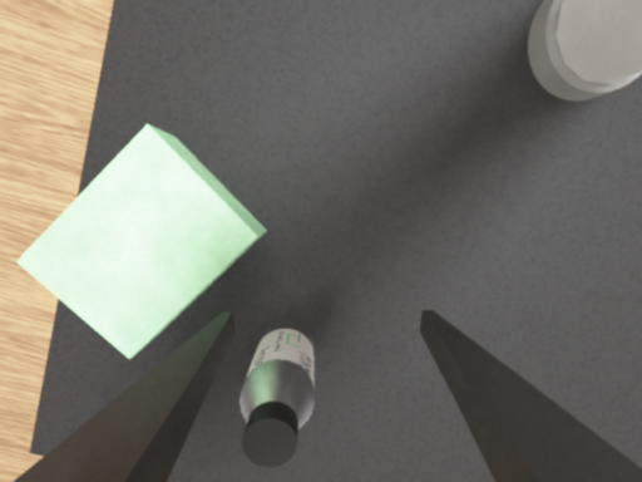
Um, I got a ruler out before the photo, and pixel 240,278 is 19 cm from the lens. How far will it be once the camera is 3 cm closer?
16 cm
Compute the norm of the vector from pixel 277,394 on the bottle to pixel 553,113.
approx. 24.1 cm
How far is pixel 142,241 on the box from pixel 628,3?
approx. 26.6 cm
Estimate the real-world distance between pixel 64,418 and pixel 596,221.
approx. 41.1 cm
